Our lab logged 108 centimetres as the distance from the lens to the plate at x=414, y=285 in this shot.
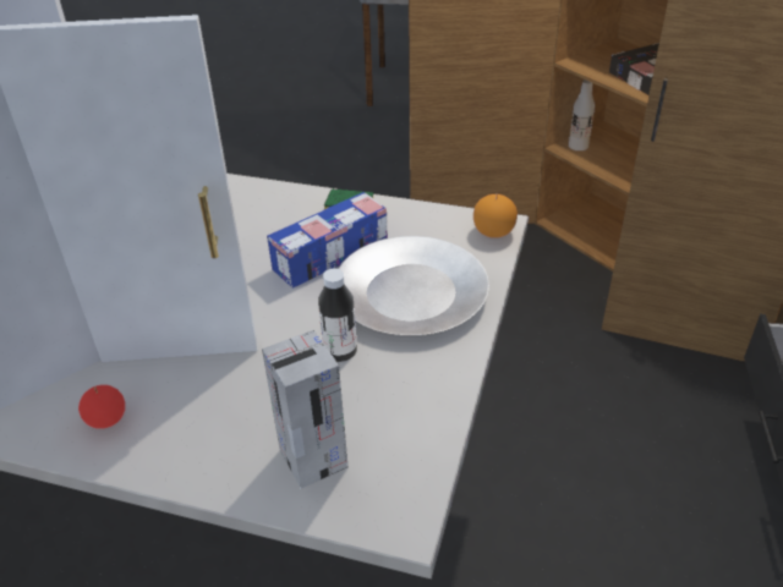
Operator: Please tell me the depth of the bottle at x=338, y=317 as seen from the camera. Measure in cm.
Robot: The camera is 92.8 centimetres from the bottle at x=338, y=317.
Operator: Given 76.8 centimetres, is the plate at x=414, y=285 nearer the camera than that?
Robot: no
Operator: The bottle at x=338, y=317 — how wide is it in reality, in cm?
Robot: 4 centimetres wide.
